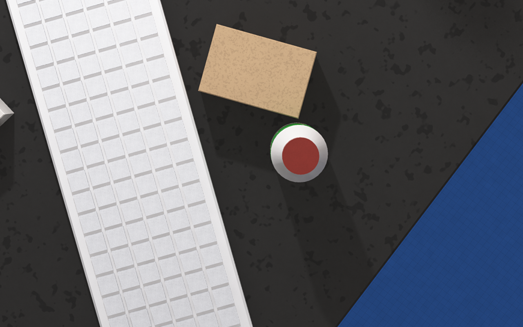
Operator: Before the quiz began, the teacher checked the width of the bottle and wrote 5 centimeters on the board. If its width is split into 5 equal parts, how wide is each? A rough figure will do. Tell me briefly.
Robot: That would be 1 centimeter.
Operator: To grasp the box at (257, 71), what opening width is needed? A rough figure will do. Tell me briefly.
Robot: The box at (257, 71) measures 6 centimeters across.
